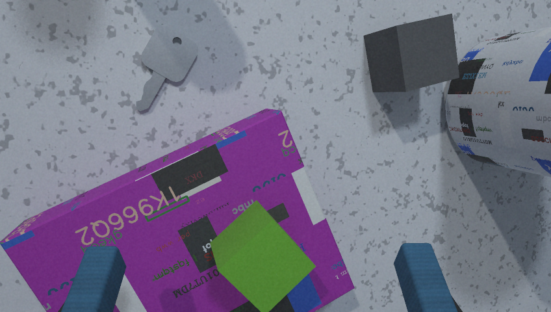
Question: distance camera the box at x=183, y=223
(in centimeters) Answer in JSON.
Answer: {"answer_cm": 15.9}

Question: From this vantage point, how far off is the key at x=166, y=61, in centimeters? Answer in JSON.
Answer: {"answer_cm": 17.1}

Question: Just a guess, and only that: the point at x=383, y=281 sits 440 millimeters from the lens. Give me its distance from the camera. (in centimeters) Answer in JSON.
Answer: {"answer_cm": 22.5}

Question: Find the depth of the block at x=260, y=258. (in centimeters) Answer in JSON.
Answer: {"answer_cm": 14.1}

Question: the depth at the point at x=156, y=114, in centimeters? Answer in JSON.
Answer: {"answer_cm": 17.6}

